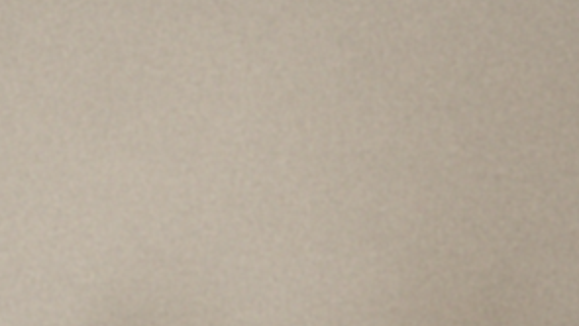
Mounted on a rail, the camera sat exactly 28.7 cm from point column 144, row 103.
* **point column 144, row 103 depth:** 28.7 cm
